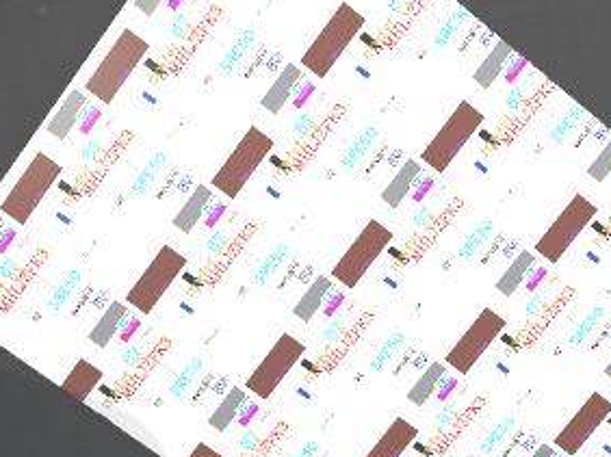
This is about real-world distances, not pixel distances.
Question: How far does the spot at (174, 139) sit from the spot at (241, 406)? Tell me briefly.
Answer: approx 10.6 centimetres

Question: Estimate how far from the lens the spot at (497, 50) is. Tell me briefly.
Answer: 19.5 centimetres from the camera.

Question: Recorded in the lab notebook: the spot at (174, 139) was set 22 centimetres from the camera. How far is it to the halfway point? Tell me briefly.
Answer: It works out to 11 centimetres.

